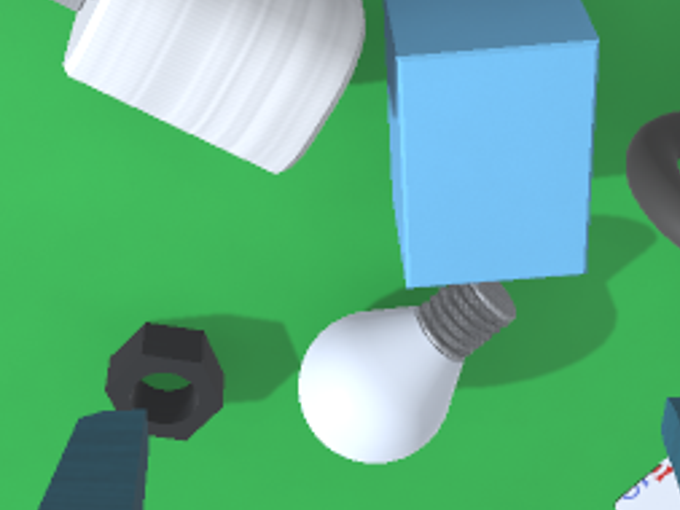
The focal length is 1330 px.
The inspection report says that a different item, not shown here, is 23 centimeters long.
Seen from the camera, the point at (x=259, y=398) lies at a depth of 35 centimeters.
